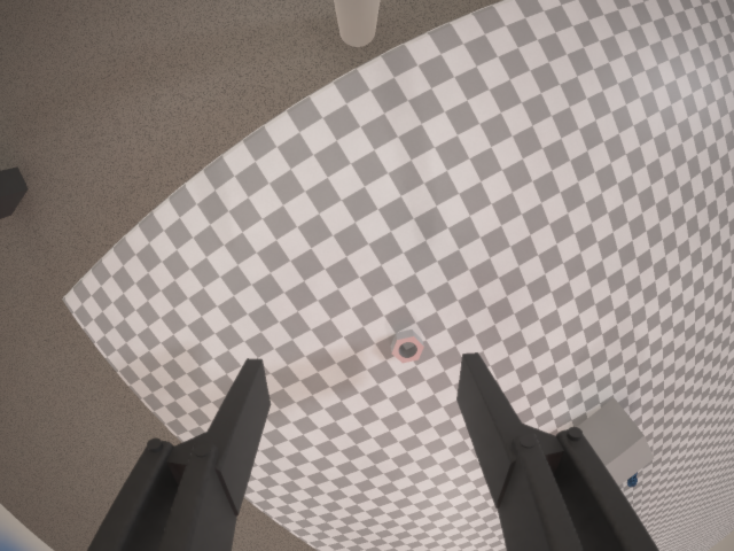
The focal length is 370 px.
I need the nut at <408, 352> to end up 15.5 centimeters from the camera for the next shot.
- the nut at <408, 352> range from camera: 16.7 centimeters.
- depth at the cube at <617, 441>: 16.5 centimeters.
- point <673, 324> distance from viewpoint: 17.1 centimeters.
